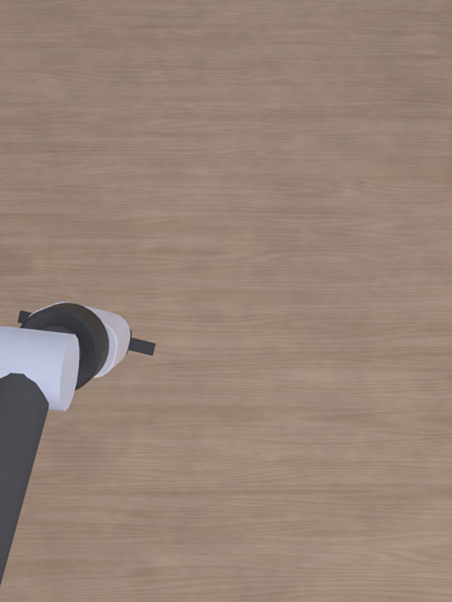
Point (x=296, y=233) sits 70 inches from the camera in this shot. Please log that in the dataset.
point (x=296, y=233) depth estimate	70 inches.
